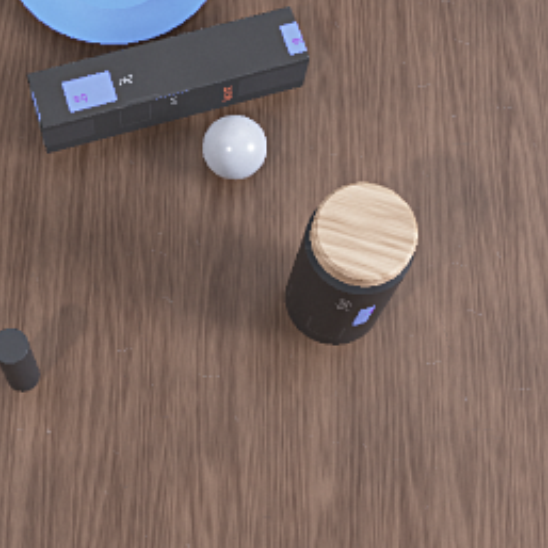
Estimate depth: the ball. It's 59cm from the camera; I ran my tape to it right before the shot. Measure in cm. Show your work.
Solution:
Distance = 59.0 cm (as stated)
Answer: 59.0 cm
